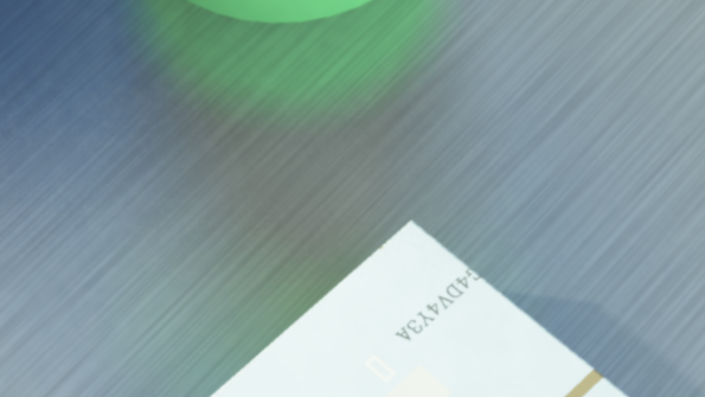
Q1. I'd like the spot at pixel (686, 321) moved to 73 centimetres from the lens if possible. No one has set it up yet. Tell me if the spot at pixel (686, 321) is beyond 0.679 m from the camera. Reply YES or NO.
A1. NO

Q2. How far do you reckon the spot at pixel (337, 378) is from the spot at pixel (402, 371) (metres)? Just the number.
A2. 0.015

